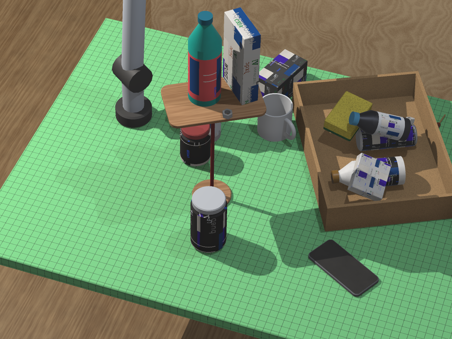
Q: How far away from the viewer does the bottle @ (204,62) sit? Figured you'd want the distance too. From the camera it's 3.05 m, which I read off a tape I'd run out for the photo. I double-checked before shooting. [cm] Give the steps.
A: Depth ≈ 305.0 cm, as given
There's nothing to calculate: the depth is 305.0 cm.
